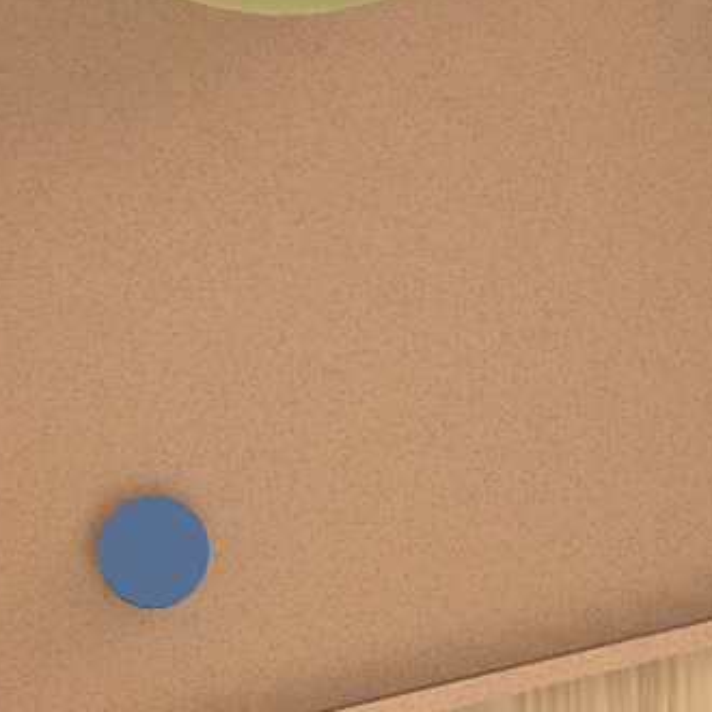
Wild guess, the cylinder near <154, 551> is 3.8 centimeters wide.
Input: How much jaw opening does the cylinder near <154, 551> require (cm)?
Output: 3.7
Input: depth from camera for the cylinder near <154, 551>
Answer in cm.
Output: 119.9
